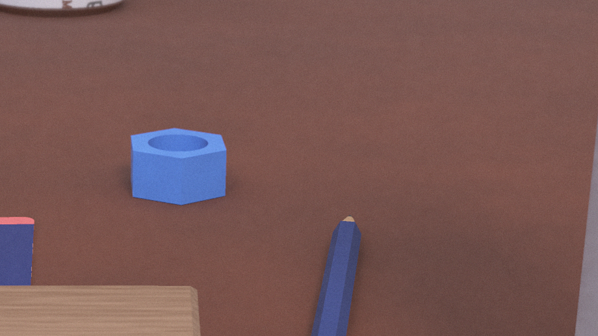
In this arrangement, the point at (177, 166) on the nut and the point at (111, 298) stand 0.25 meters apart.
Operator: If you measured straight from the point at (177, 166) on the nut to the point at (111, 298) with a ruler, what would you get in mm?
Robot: From what you told me, 250 mm.
